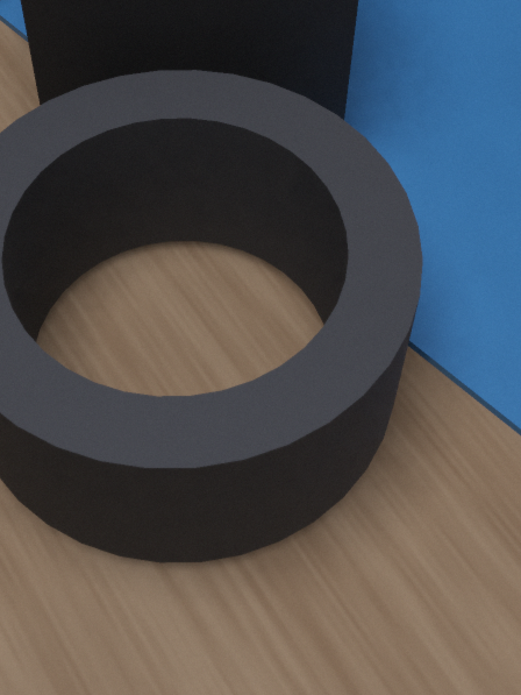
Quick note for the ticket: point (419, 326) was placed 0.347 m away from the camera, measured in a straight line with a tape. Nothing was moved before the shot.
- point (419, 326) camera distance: 0.347 m
